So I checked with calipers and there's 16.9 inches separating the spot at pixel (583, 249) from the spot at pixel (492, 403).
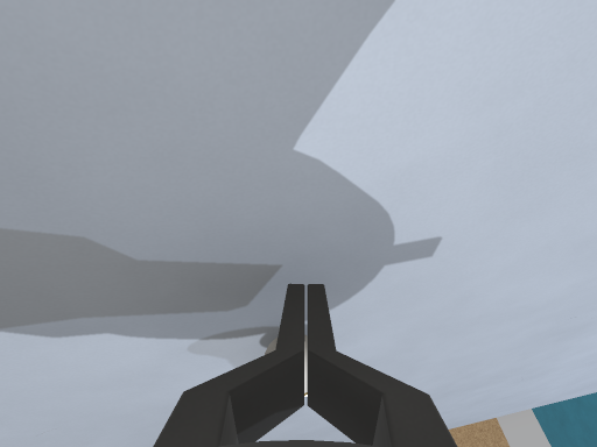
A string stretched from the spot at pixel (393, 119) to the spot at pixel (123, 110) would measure 2.4 inches.
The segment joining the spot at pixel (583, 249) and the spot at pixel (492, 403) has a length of 16.9 inches.
